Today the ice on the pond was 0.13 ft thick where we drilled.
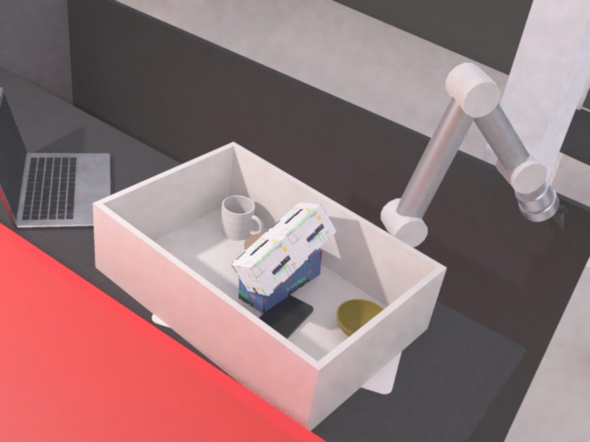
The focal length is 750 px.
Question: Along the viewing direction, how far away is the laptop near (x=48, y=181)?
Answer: Around 6 ft.

